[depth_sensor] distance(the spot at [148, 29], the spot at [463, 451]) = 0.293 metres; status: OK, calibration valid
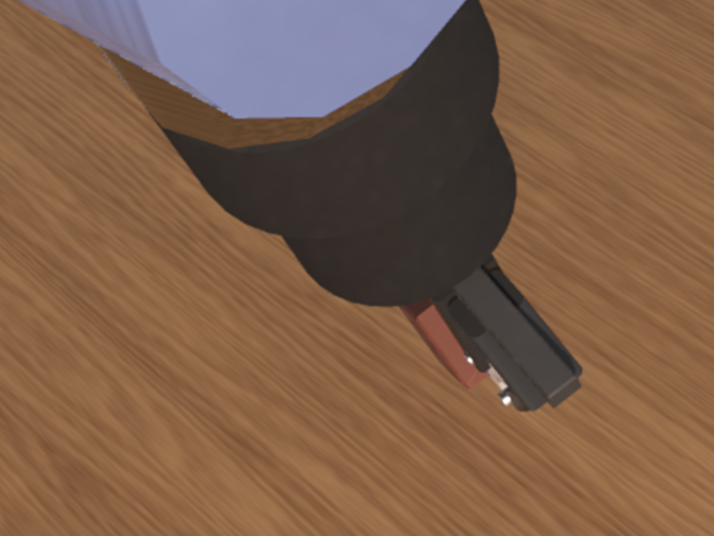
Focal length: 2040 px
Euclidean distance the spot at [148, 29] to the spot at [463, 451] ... 0.293 metres
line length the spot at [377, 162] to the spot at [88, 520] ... 0.22 metres
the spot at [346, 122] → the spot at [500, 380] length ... 0.091 metres
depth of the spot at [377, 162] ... 0.296 metres
